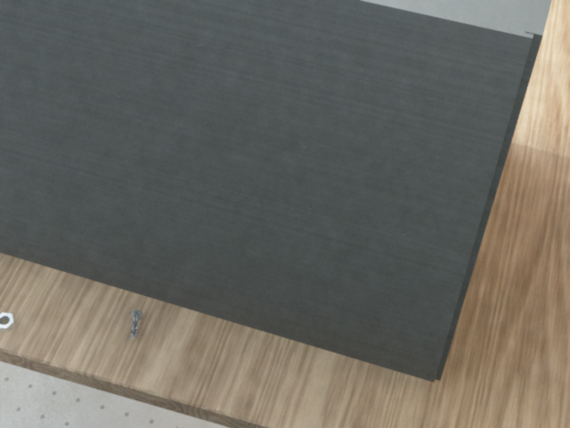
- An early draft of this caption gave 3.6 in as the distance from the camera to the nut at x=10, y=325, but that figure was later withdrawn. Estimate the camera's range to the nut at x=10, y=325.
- 35 in
